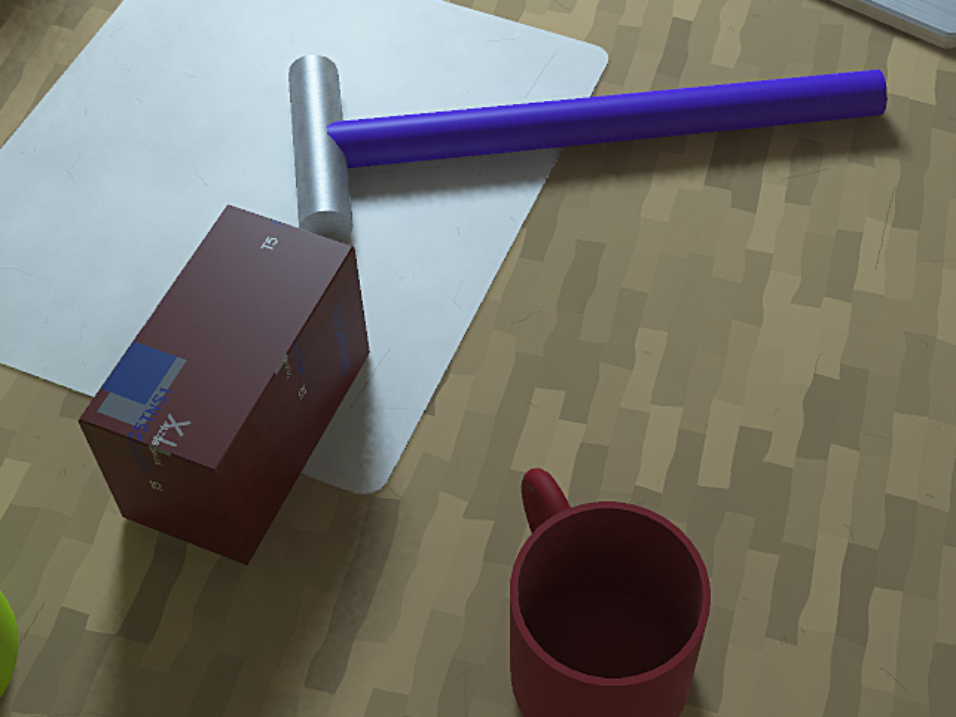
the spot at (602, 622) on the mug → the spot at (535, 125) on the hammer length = 27.3 cm.
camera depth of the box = 59.2 cm.
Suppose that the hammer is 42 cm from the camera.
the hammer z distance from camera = 42 cm.
